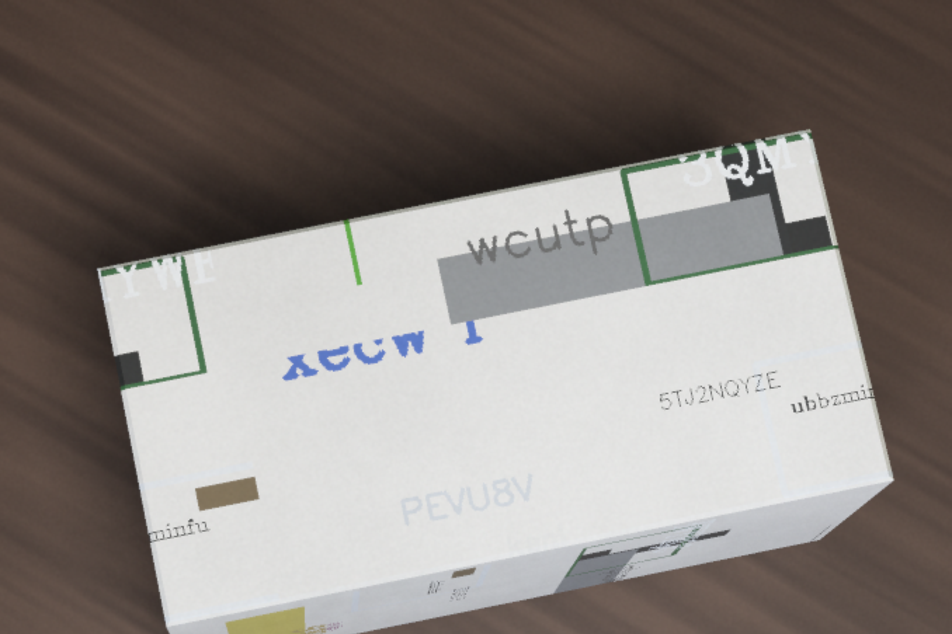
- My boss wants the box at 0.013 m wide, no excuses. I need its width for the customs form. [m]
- The box: about 0.119 m.
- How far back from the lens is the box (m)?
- Approximately 0.505 m.
